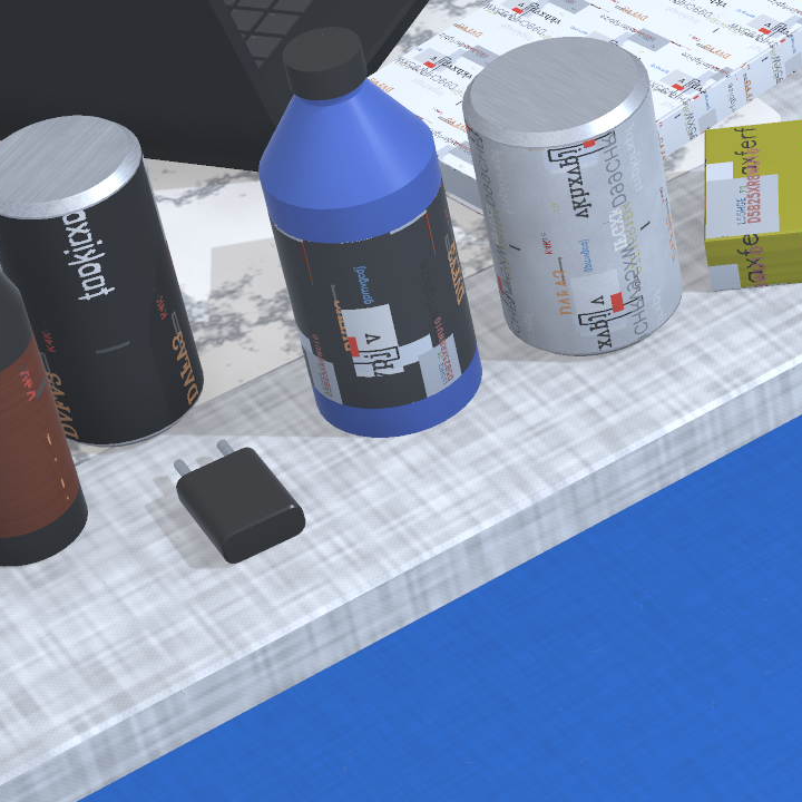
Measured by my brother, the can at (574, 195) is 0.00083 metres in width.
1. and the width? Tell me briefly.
Roughly 0.07 metres. The 0.00083 metres figure must have the wrong number or unit.
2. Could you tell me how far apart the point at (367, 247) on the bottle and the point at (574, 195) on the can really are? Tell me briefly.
Somewhere around 0.09 metres.
